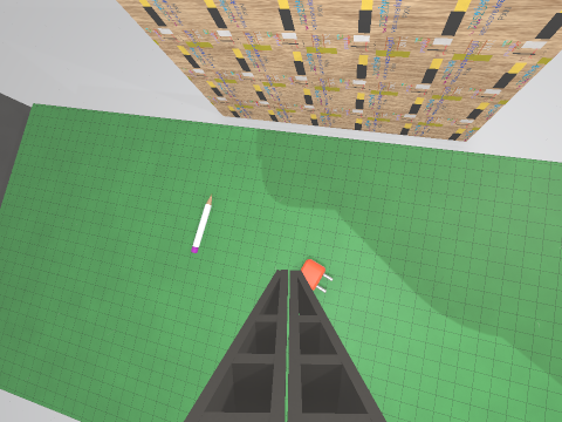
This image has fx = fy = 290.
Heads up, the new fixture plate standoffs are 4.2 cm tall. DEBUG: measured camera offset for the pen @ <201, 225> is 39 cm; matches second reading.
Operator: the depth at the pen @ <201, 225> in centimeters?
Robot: 39 cm
